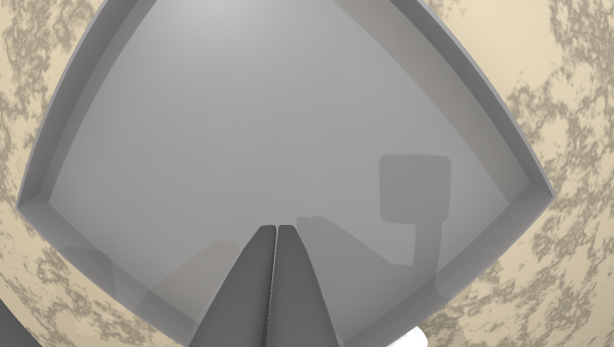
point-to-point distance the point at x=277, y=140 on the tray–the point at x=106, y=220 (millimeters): 130
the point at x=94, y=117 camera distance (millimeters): 154
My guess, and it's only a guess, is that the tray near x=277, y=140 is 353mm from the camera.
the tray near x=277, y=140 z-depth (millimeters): 163
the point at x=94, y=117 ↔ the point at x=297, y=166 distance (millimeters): 127
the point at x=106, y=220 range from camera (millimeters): 178
